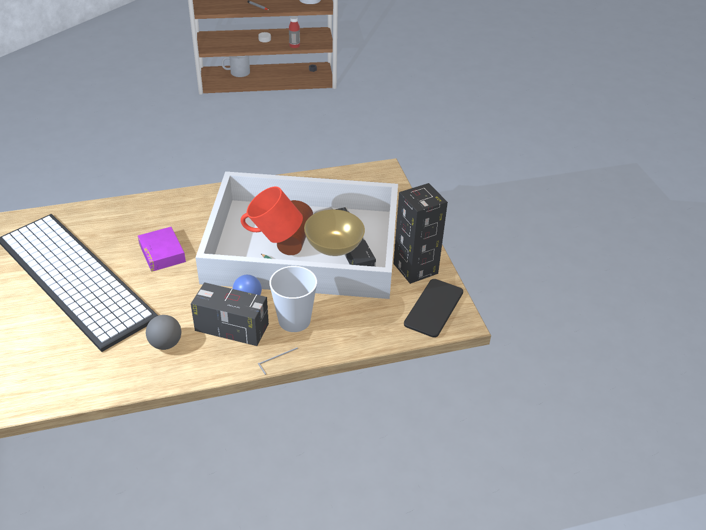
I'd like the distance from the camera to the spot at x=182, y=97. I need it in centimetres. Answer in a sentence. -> In camera coordinates, the spot at x=182, y=97 has a depth of 338cm.
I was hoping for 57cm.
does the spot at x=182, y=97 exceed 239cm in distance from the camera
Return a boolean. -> True
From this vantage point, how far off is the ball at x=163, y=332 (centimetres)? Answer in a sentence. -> The range from the camera to the ball at x=163, y=332 is 150cm.
